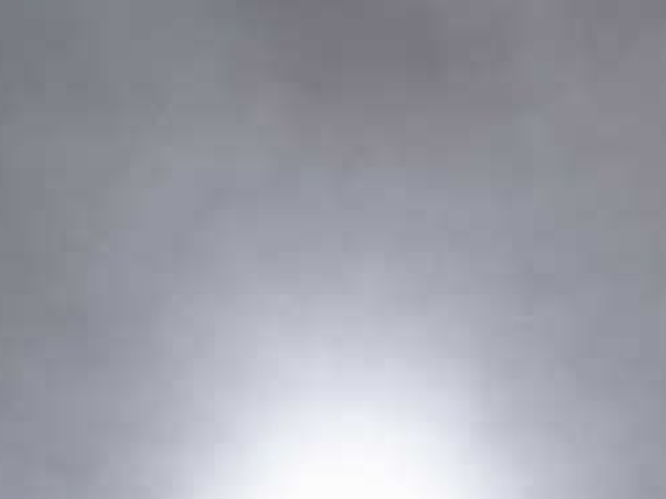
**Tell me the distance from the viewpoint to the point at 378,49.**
0.28 m

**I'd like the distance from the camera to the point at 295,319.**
0.319 m

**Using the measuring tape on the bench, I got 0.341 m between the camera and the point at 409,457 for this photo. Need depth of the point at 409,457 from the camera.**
0.341 m

